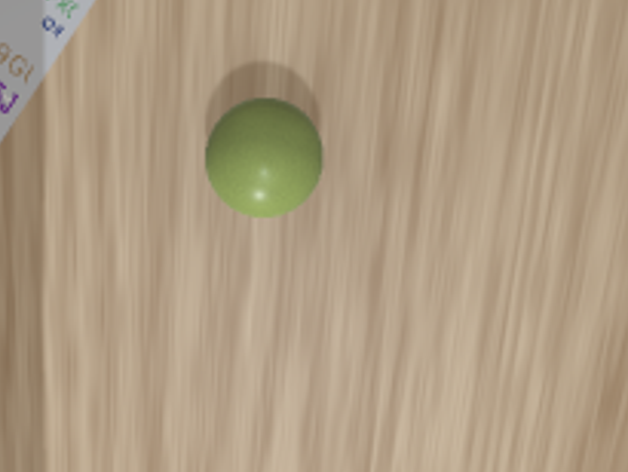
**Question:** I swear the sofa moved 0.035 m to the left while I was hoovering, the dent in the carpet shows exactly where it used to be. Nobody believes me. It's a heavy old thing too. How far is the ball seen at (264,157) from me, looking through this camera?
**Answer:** 0.278 m

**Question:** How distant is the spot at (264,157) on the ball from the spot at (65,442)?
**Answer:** 0.149 m

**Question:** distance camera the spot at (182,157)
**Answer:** 0.317 m

